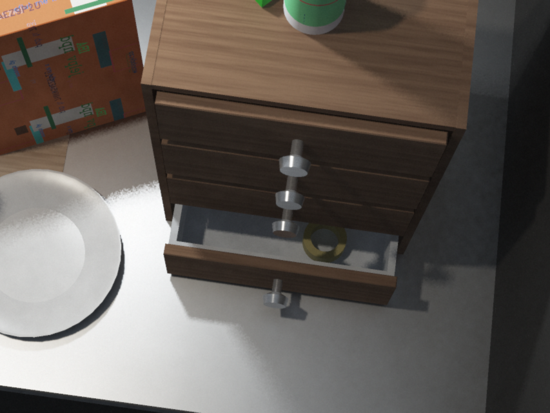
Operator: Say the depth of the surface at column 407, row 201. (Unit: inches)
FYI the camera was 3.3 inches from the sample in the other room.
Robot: About 44.1 inches
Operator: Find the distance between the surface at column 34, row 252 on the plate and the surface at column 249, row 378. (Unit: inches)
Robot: About 10.9 inches
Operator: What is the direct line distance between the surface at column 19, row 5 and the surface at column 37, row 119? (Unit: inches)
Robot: About 8.2 inches
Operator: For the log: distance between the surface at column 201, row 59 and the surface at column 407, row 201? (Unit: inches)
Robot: About 10.3 inches
